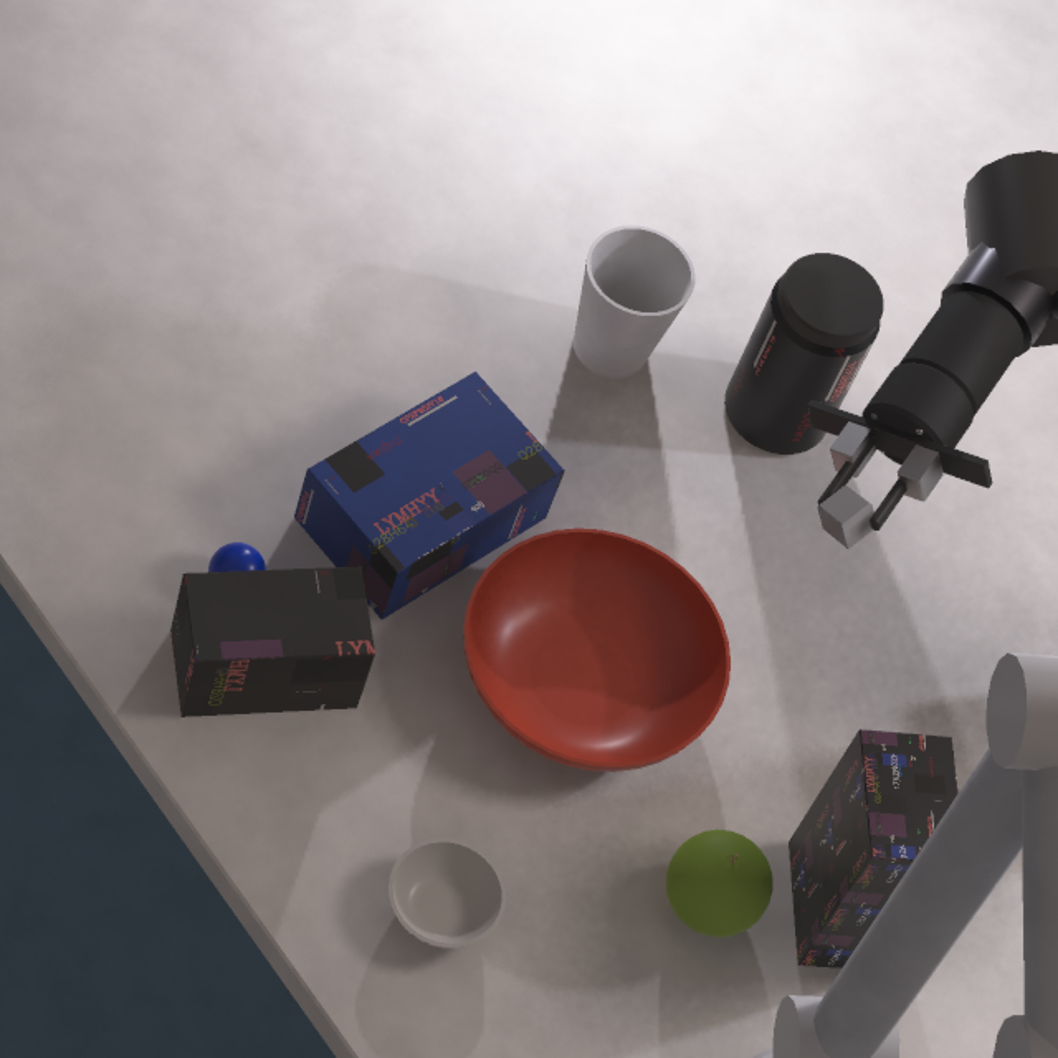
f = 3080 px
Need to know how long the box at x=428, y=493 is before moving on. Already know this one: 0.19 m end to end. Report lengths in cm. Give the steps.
True size ≈ 19.0 cm (as stated)
No estimate is needed, so the answer is 19.0 cm.
